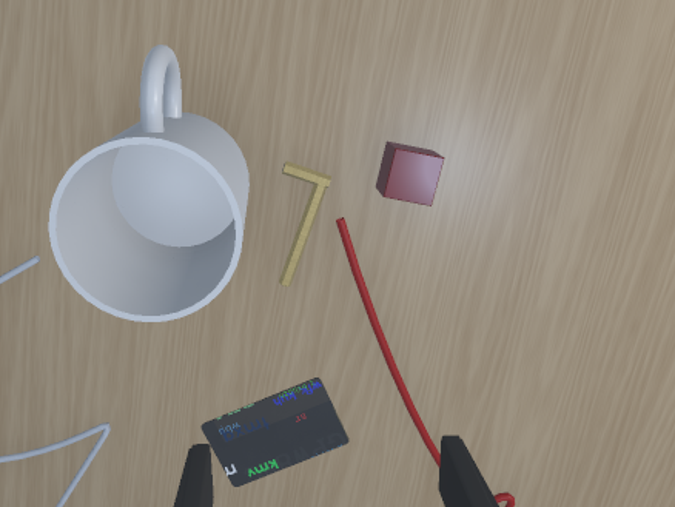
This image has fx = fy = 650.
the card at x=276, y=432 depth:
431 mm.
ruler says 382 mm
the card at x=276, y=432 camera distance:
382 mm.
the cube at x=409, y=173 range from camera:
317 mm.
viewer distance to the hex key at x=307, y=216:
338 mm.
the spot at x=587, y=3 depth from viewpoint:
326 mm.
